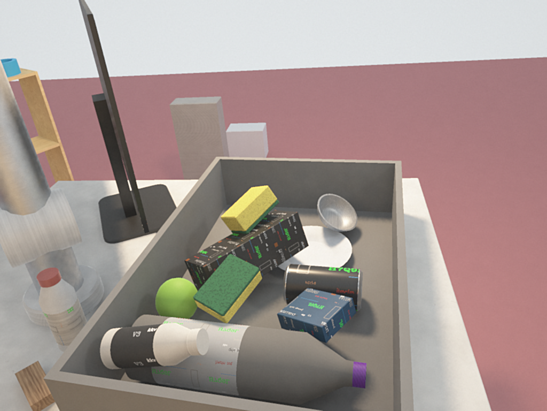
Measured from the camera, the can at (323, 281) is 69.4 cm away.
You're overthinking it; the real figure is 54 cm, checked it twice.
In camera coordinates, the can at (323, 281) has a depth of 54 cm.
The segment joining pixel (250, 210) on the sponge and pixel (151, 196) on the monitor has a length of 32.9 cm.
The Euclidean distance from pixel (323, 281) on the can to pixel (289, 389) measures 15.3 cm.
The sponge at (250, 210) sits 59.7 cm from the camera.
